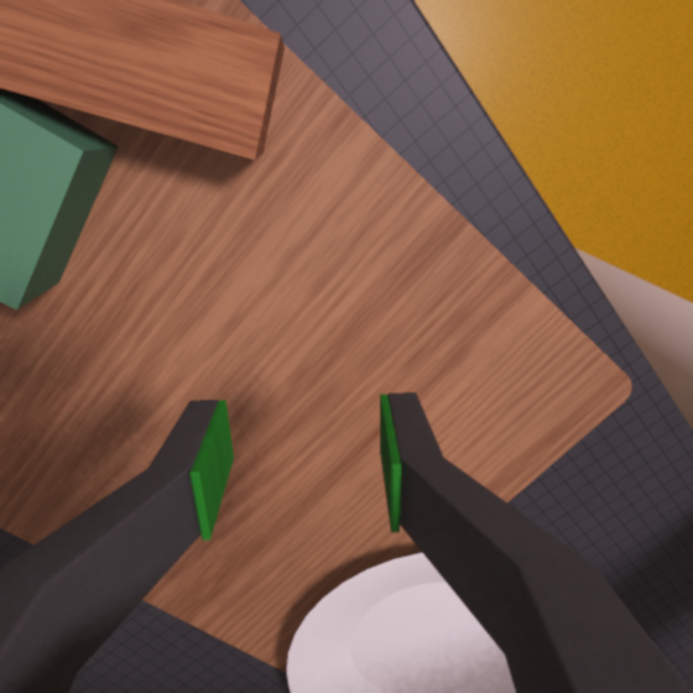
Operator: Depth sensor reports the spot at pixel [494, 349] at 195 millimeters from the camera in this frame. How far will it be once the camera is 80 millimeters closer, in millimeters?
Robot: 115 millimeters
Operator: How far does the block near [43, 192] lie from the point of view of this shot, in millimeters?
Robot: 138 millimeters
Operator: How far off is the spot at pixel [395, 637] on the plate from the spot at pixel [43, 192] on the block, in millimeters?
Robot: 232 millimeters
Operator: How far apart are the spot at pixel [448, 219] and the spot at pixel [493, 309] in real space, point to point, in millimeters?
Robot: 37 millimeters
